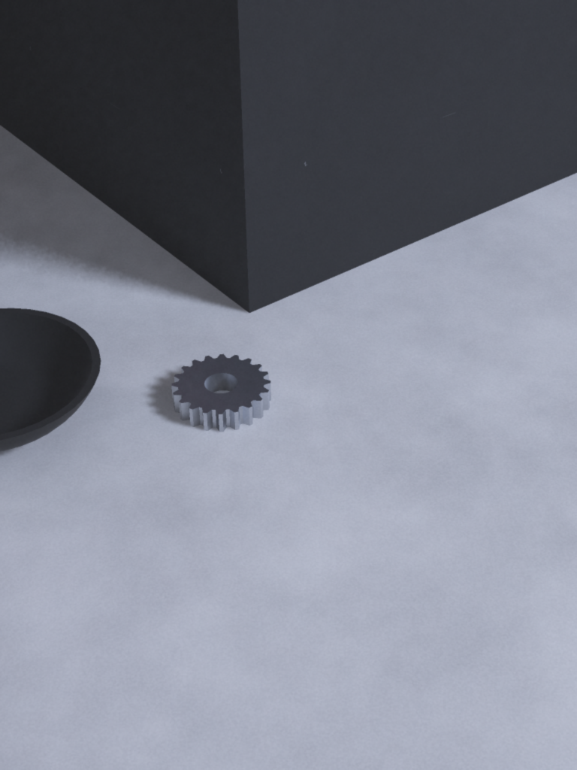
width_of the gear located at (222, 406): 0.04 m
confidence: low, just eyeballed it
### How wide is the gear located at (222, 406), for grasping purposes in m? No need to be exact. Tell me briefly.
The physical width of the gear located at (222, 406) comes out to 0.03 m.

